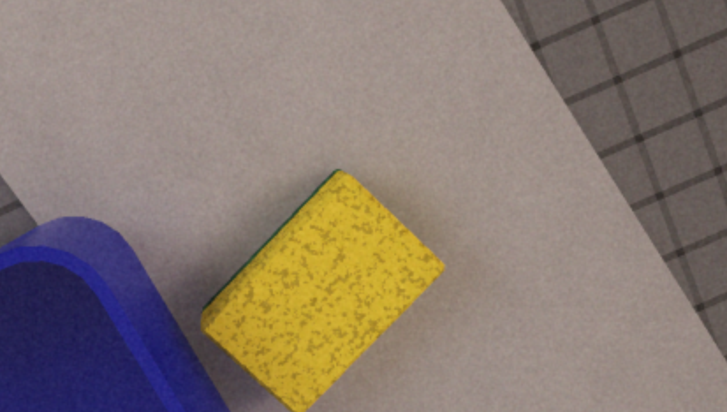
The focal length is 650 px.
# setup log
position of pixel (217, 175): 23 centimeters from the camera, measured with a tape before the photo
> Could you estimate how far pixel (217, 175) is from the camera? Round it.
23 centimeters
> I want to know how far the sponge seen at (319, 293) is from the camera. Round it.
22 centimeters
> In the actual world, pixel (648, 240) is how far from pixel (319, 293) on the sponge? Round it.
13 centimeters
